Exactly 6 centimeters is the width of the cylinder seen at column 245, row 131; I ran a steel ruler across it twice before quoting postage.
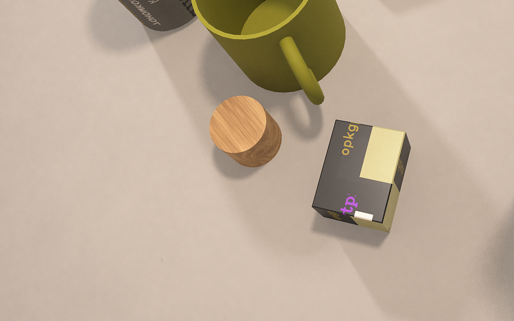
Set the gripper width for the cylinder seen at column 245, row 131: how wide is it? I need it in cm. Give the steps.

True size ≈ 6.0 cm (as stated)
There's nothing to calculate: the width is 6.0 cm.
